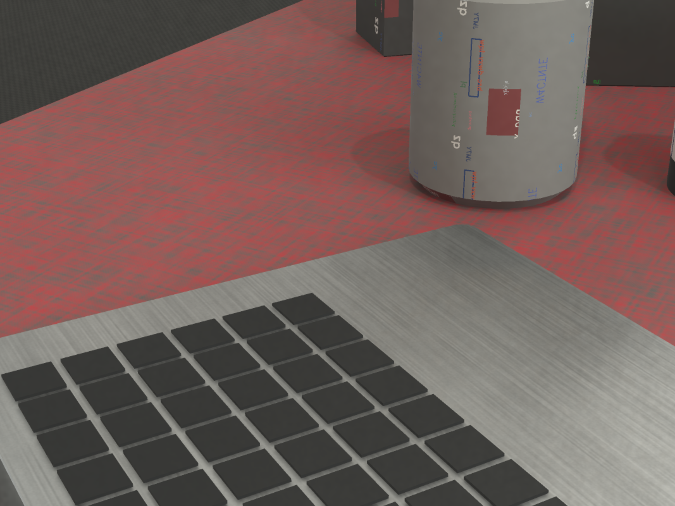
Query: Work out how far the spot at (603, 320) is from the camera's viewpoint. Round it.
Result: I'd estimate 15 inches.
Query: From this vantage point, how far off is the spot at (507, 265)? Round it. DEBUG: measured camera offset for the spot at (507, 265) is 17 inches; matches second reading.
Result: That's given as 17 inches.
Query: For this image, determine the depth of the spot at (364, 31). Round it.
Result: 30 inches from the camera.
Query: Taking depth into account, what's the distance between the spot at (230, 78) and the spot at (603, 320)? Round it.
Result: It comes to 14 inches.
